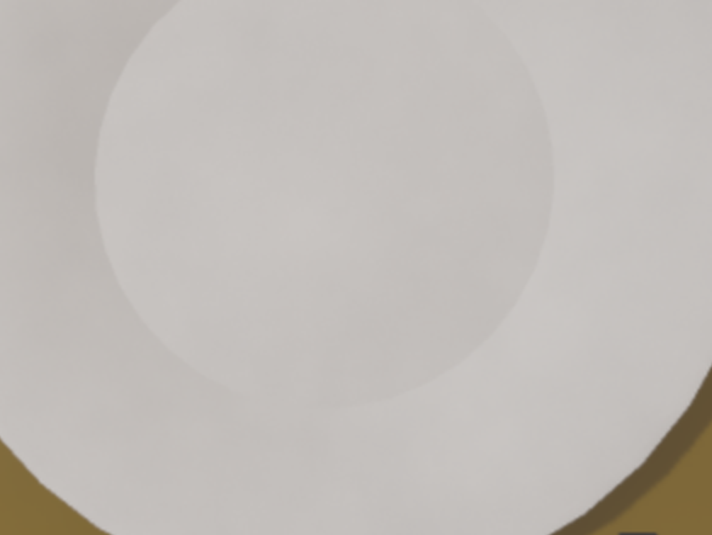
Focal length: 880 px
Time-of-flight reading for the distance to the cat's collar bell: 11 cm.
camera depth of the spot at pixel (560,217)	23.9 cm
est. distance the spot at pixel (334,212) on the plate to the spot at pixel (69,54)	7.9 cm
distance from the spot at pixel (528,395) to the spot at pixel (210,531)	8.7 cm
